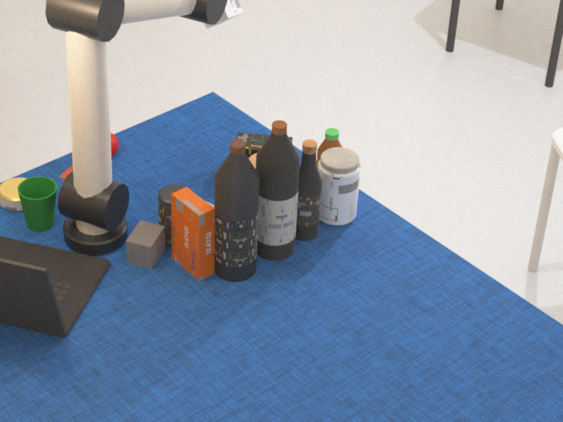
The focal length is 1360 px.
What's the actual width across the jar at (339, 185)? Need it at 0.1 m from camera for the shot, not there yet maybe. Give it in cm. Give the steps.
Distance ≈ 286.3 cm
Edge pixels: (321, 186), (358, 186)
Span in the image = 358 − 321 = 37 px
Physical span = distance × span in the image / focal length = 286.3 × 37 / 1360 = 7.8 cm
